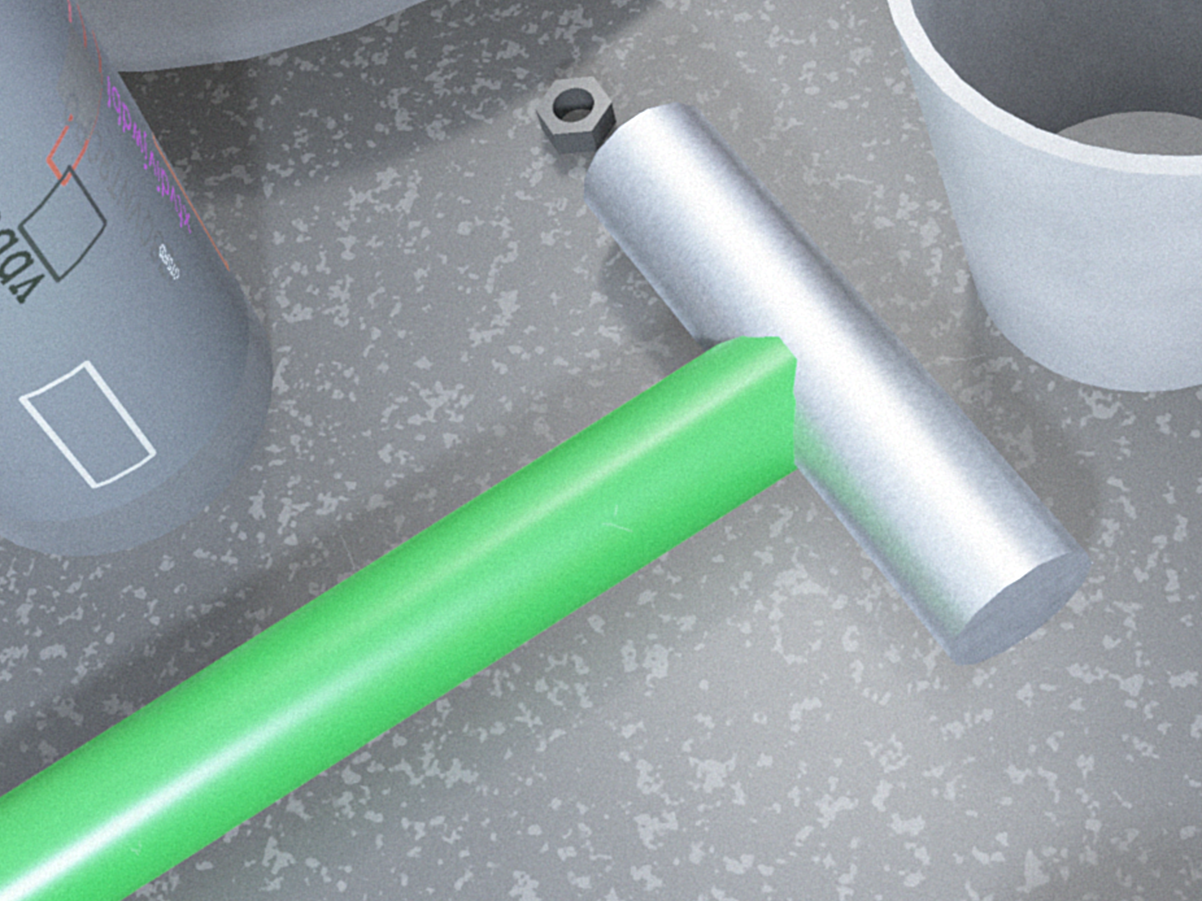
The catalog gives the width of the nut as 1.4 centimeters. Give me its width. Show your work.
True size = 1.4 cm (as stated)
So the width is 1.4 cm.
